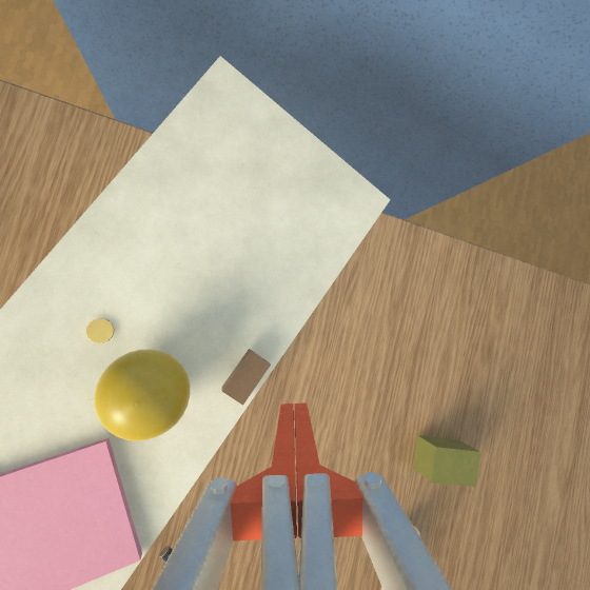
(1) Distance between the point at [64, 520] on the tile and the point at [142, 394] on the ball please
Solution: roughly 5.5 in
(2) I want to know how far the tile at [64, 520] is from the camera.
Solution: Roughly 10.8 in.
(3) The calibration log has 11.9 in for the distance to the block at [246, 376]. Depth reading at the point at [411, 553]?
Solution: That's 2.9 in.
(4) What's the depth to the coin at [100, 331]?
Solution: That's 11.5 in.
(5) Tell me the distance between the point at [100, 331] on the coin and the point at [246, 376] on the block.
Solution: 5 in
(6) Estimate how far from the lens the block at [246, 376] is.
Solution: It's 11.9 in away.
